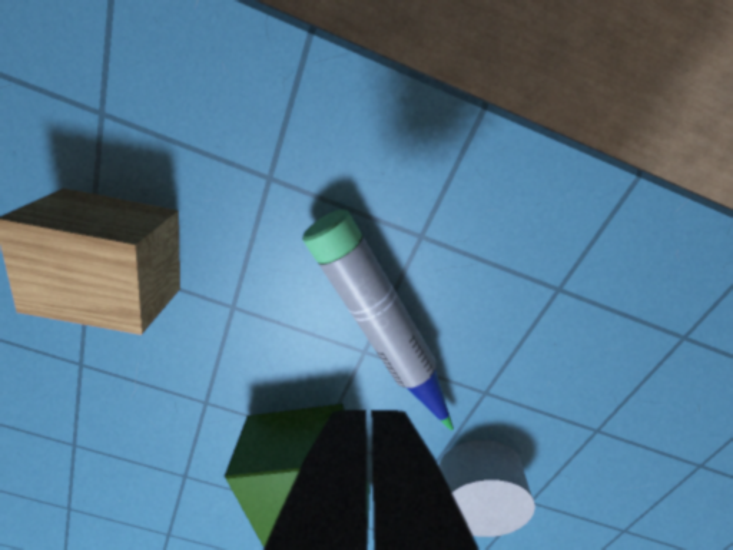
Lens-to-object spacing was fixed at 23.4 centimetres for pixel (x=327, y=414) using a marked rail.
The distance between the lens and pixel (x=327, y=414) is 23.4 centimetres.
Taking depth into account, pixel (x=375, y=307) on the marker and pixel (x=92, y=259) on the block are 11 centimetres apart.
